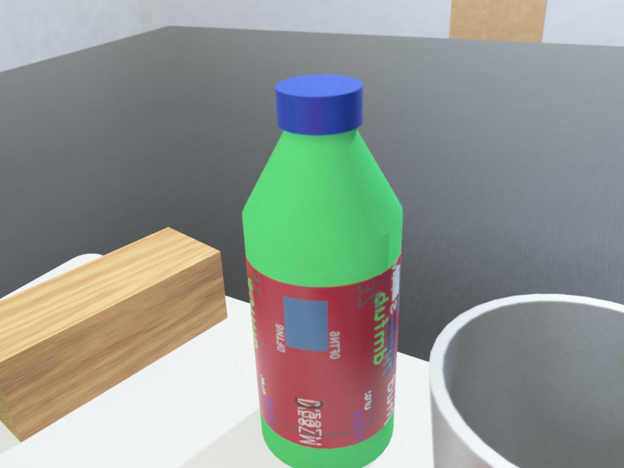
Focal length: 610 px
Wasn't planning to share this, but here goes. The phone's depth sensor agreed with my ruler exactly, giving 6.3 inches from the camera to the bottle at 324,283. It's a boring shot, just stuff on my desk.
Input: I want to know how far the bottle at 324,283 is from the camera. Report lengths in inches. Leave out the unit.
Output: 6.3
